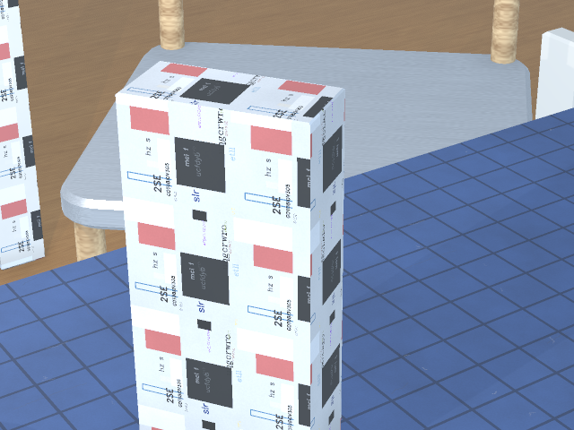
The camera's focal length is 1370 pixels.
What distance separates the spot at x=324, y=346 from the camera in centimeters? 60.5 centimeters
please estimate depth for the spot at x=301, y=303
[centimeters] 57.8 centimeters
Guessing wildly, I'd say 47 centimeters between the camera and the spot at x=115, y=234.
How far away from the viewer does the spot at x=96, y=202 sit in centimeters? 124.2 centimeters
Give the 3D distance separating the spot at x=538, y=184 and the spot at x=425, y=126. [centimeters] 47.8 centimeters
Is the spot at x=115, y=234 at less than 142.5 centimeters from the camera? no
